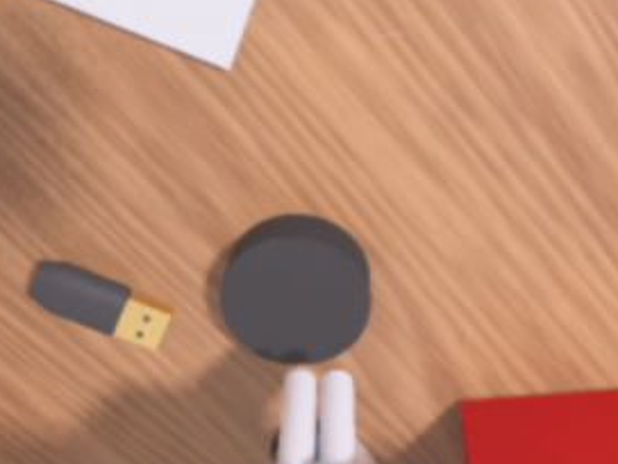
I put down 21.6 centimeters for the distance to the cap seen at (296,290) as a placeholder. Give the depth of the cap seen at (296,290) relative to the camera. 19.4 centimeters.
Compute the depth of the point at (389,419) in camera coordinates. 22.6 centimeters.
